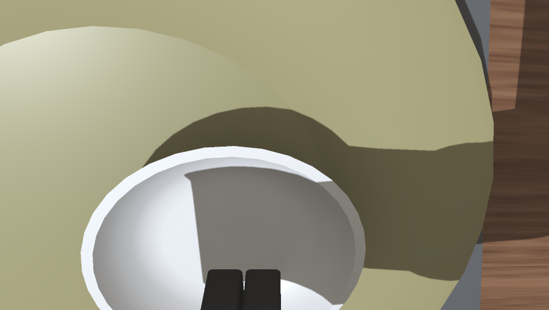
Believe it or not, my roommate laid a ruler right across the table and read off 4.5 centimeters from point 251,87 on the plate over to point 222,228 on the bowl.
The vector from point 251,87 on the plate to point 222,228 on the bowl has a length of 4.5 centimeters.
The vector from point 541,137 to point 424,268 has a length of 5.9 centimeters.
